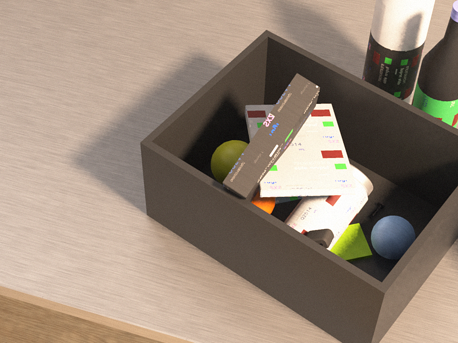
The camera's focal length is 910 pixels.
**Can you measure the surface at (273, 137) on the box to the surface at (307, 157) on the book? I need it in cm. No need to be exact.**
About 9 cm, straight-line.

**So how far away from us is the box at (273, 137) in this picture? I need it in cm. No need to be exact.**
Close to 122 cm.

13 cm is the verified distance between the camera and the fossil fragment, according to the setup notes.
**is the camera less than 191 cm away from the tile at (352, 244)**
Yes

